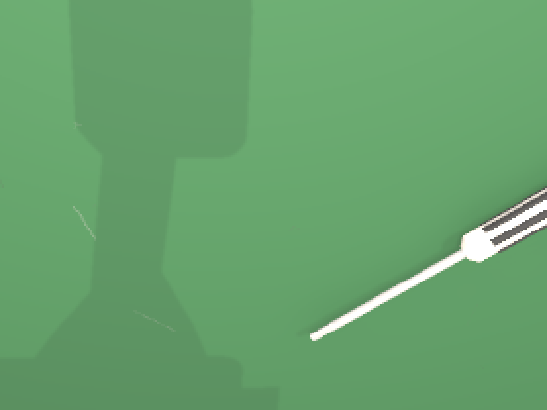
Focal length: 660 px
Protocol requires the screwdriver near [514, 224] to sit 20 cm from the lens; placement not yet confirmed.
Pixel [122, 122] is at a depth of 21.1 cm.
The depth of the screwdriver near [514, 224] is 23.9 cm.
